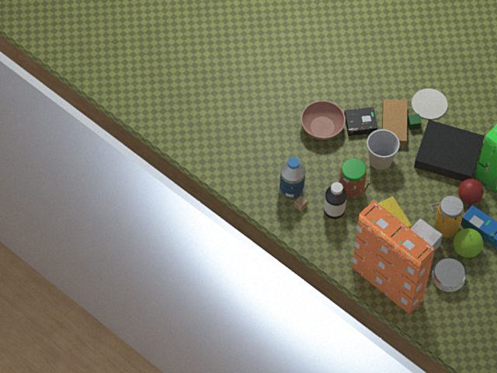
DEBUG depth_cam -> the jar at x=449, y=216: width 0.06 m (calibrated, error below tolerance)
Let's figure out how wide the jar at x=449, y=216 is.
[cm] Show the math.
Actual span = 6.0 cm (your figure)
There's nothing to calculate: the width is 6.0 cm.
